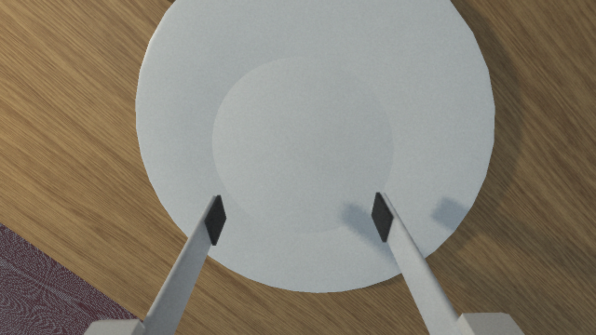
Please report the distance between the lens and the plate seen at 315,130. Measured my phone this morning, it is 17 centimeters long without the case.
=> Seen from the camera, the plate seen at 315,130 lies at a depth of 16.7 centimeters.
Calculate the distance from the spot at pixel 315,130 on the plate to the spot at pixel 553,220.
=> A straight line from the spot at pixel 315,130 on the plate to the spot at pixel 553,220 would be 20.1 centimeters long.
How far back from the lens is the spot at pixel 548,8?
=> The spot at pixel 548,8 is at a depth of 12.5 centimeters.
